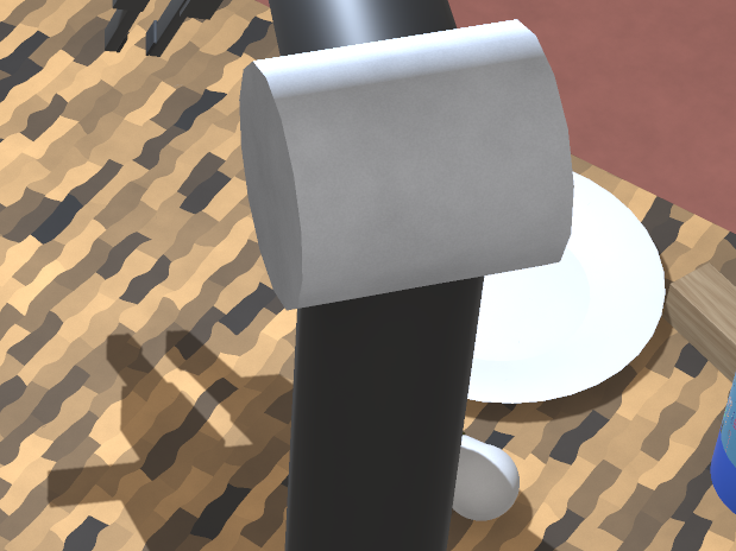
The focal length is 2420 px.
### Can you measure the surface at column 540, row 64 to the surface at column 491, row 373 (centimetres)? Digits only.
81.5

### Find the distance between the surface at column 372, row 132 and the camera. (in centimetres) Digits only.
80.3

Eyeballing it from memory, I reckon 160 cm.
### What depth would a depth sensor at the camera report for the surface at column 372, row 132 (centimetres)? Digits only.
80.3

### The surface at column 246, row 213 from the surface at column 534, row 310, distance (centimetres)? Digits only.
21.9

